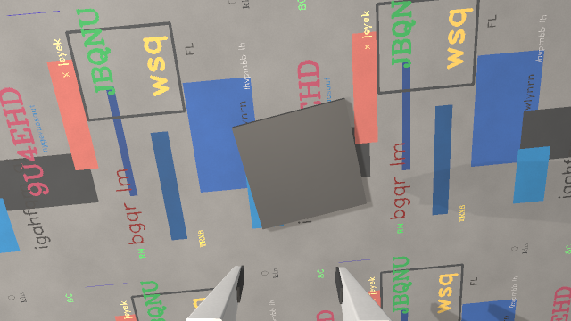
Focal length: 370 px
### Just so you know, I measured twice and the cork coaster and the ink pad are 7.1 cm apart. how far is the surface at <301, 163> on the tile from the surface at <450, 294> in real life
Approximately 17 cm.

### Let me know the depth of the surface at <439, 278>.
Approximately 29.7 cm.

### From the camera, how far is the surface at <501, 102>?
Approximately 25.7 cm.

